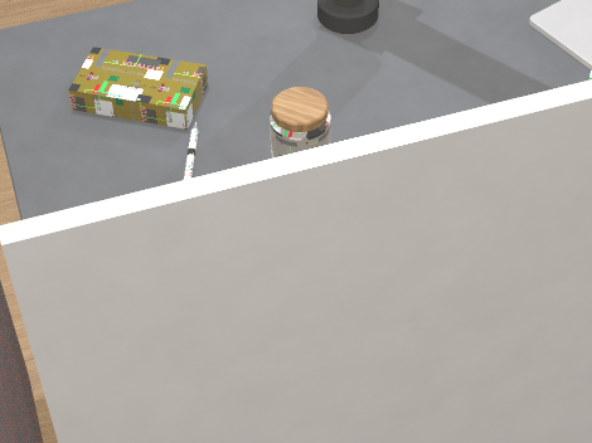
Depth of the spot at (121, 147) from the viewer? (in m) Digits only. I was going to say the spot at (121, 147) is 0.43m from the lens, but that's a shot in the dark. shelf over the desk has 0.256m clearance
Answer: 1.6
